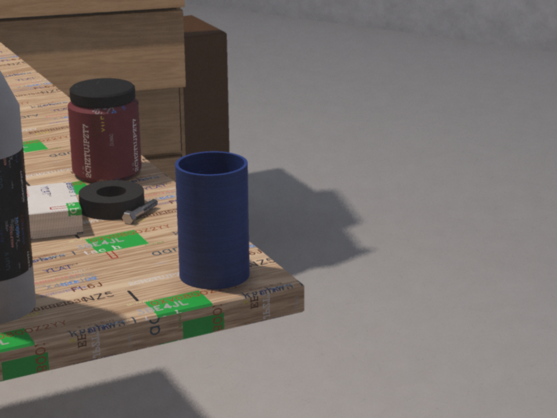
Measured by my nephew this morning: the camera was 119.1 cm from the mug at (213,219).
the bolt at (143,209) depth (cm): 138.3
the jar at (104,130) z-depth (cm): 145.4
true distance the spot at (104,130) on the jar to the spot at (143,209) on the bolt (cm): 12.3
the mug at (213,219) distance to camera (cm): 119.1
